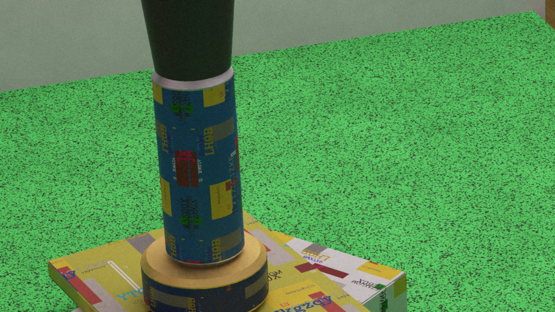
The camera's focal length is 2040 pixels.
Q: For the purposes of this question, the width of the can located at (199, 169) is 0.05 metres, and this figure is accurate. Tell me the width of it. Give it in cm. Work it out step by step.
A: Actual size = 5.0 cm (as stated)
There's nothing to calculate: the width is 5.0 cm.
